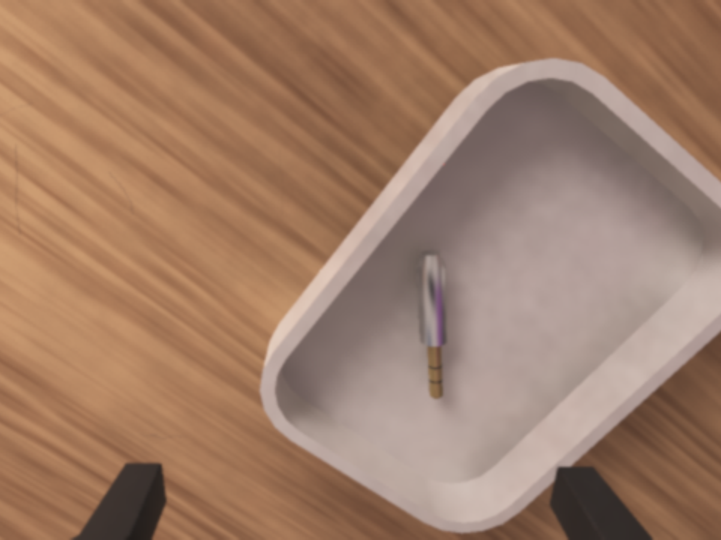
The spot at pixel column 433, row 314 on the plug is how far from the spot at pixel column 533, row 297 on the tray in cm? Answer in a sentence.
Measured in 3D, the distance from the spot at pixel column 533, row 297 on the tray to the spot at pixel column 433, row 314 on the plug is 5 centimetres.
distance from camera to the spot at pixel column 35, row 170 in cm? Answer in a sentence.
The camera is separated from the spot at pixel column 35, row 170 by 20.3 centimetres.
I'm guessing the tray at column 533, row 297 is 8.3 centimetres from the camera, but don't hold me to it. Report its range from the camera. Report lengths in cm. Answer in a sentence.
The scene depth at the tray at column 533, row 297 is 23.4 centimetres.
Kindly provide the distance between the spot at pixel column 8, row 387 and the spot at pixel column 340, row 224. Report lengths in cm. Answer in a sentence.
Taking depth into account, the spot at pixel column 8, row 387 and the spot at pixel column 340, row 224 are 18.6 centimetres apart.
